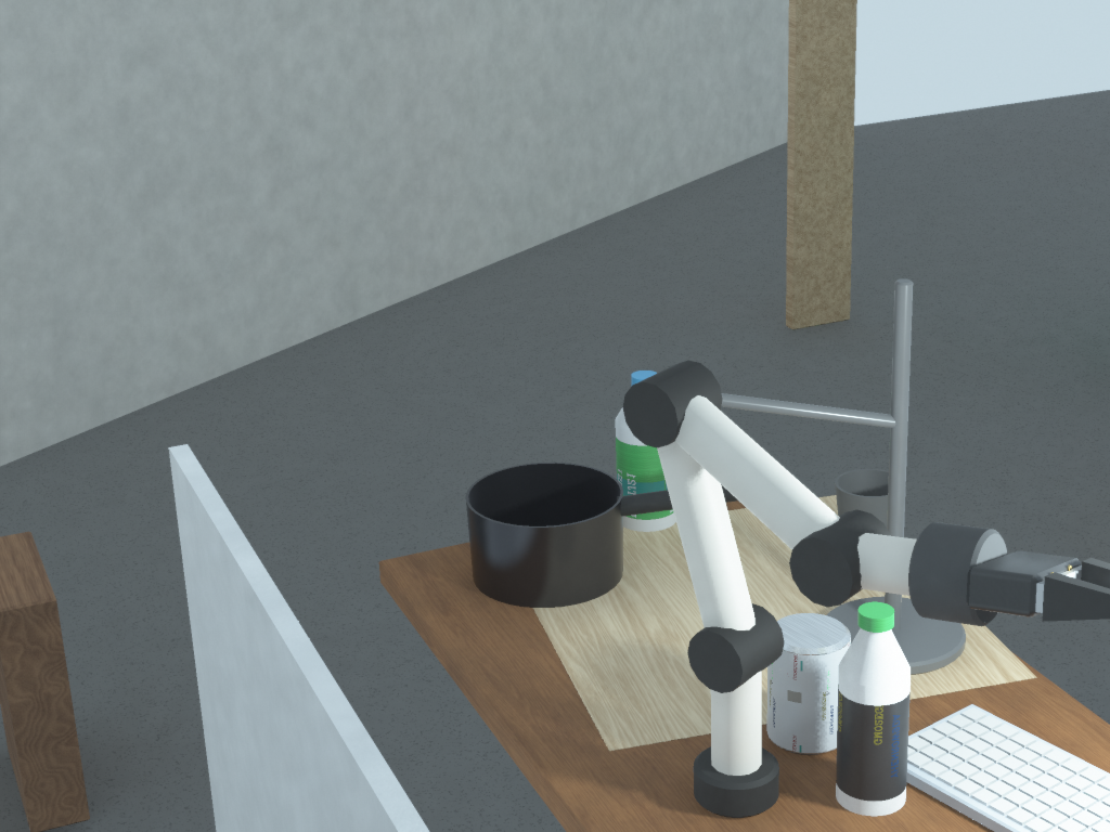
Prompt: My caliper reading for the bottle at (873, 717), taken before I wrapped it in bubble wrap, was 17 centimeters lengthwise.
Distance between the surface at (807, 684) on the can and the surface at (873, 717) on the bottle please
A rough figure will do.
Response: 9 centimeters.

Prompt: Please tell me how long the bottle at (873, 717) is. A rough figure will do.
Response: 17 centimeters.

